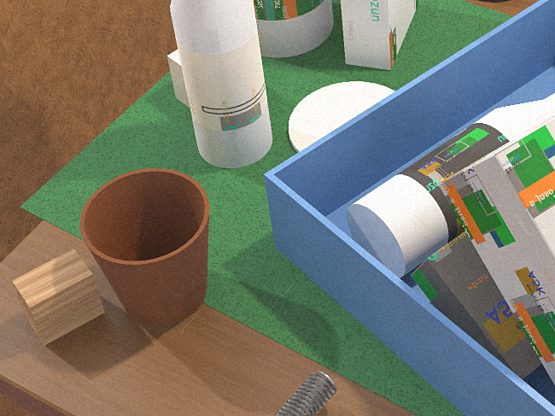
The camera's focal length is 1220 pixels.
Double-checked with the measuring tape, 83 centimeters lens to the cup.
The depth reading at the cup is 83 centimeters.
